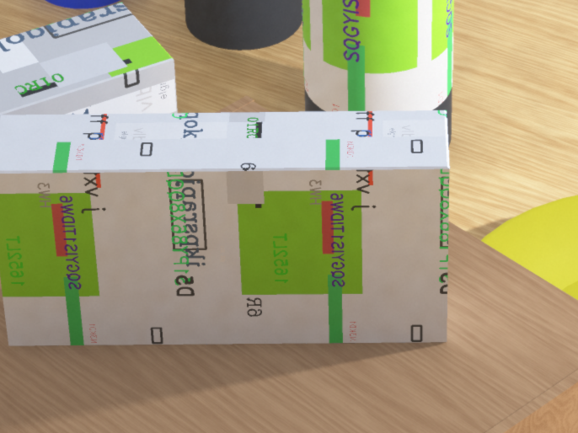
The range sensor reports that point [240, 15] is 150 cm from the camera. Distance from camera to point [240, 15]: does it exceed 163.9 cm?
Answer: no
